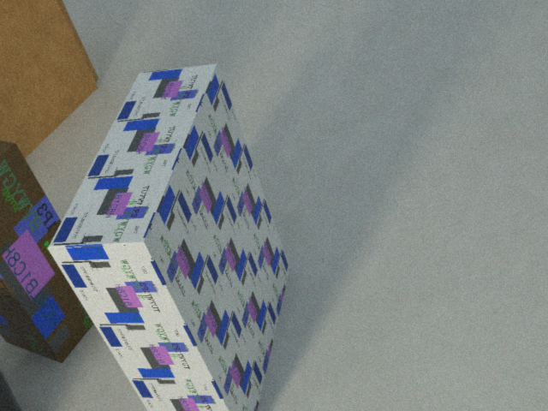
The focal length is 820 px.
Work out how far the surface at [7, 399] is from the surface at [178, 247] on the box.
I'd say 0.227 meters.
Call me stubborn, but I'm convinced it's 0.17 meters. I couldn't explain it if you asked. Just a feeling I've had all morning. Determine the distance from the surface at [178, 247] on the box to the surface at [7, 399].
About 0.227 meters apart.
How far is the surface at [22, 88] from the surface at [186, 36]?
Straight line: 0.237 meters.
